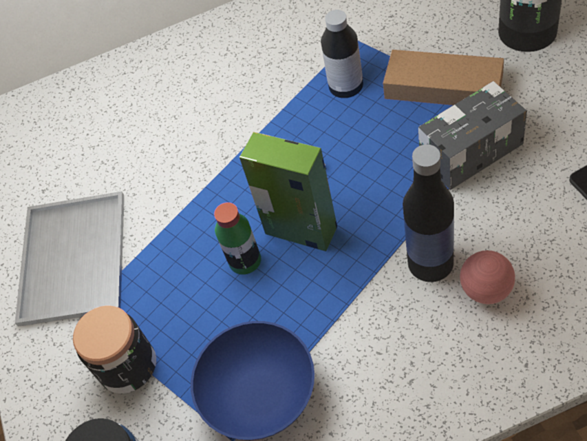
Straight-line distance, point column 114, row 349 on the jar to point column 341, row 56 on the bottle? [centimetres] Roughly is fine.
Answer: The distance is about 53 centimetres.
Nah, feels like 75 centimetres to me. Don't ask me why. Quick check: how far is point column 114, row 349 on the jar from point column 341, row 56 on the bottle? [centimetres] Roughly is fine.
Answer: Estimated: 53 centimetres.
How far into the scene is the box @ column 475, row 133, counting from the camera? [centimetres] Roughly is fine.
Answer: I'd estimate 113 centimetres.
